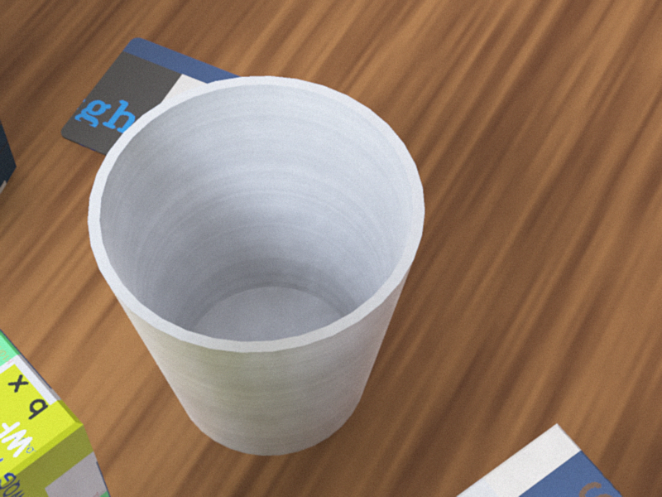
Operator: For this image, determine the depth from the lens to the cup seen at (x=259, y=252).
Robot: approx. 41.4 centimeters
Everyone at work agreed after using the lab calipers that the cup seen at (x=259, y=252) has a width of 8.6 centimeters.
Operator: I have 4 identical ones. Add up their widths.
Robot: 34.4 centimeters
